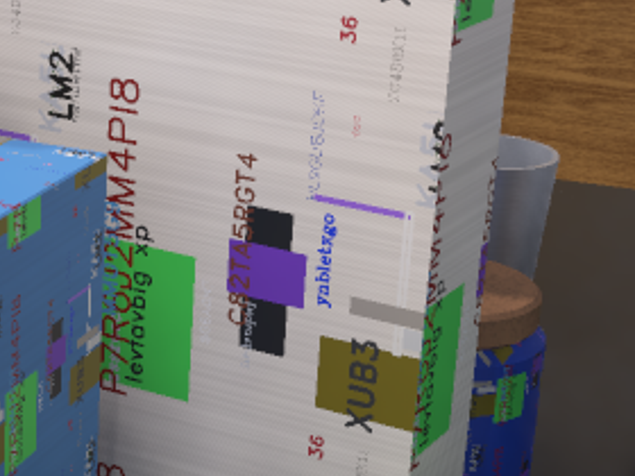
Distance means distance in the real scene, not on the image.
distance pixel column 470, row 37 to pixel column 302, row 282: 10.3 centimeters.
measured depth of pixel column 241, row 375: 69.8 centimeters.
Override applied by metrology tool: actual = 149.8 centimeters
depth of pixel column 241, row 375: 149.8 centimeters.
